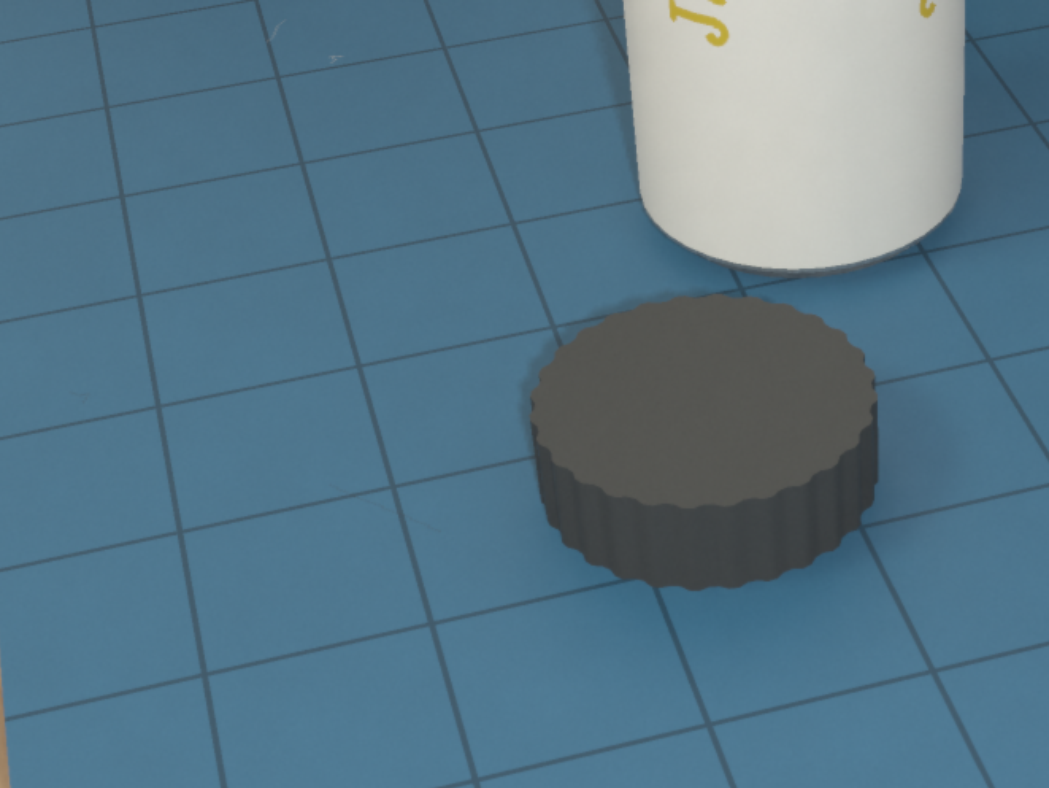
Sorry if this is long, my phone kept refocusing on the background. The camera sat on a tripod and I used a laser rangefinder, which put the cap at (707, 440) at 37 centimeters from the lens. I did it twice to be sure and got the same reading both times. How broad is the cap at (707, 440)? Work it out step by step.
Distance ≈ 37.0 cm (your figure)
Endpoints: (535, 451), (876, 433)
Size in the image = √((876 - 535)² + (451 - 433)²) = 341 px
Focal length ≈ 2400 px
Physical size = distance × size in the image / focal length = 37.0 × 341 / 2400 = 5.3 cm
